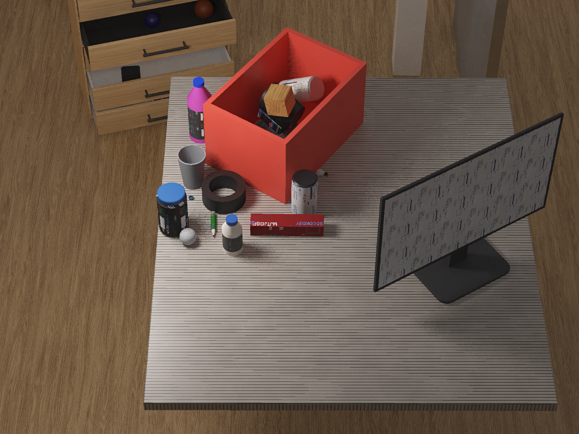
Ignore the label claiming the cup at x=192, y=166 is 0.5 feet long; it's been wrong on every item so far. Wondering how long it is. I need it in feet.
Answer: 0.4 feet.
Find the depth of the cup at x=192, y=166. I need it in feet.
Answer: 11.9 feet.
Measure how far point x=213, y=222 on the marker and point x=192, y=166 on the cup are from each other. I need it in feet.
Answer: 0.5 feet.
